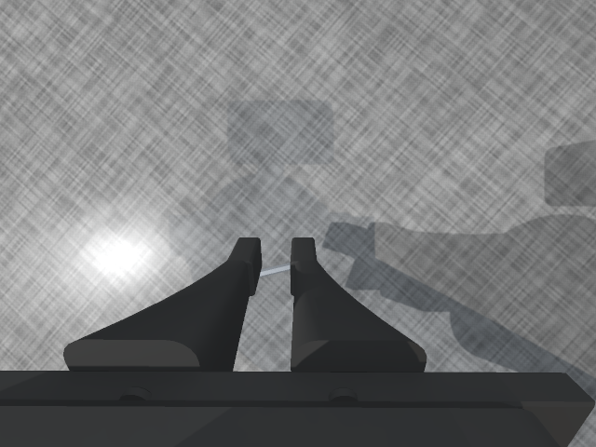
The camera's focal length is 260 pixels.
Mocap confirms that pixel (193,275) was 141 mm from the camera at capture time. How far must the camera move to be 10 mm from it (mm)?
131
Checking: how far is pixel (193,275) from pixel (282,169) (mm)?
76
